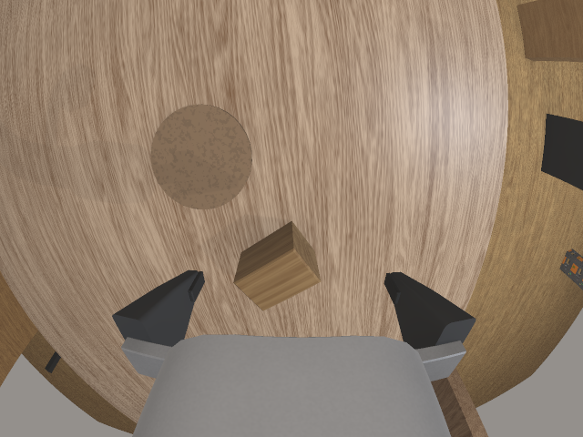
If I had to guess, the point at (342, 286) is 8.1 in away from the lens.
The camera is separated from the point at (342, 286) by 10 in.
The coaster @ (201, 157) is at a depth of 7.4 in.
